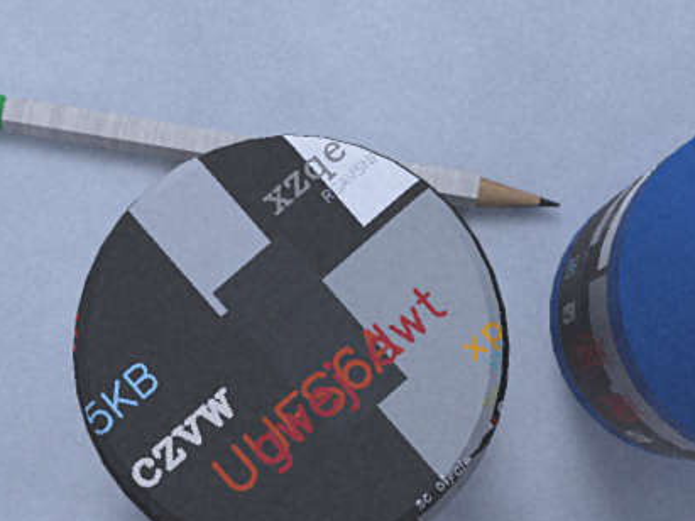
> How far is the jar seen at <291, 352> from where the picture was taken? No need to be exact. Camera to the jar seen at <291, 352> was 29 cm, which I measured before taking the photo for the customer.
29 cm
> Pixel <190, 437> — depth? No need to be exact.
About 29 cm
